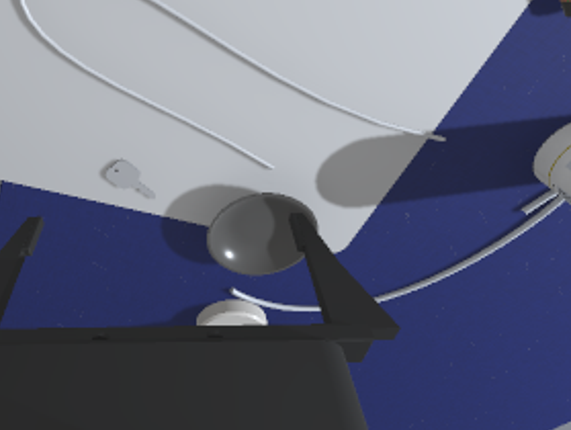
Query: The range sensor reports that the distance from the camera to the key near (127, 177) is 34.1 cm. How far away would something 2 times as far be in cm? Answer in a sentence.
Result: Going by the figure you gave, it's 68.2 cm.
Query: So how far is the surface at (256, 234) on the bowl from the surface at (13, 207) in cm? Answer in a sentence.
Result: I get 24.9 cm.
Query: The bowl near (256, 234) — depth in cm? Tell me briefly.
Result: 42 cm.
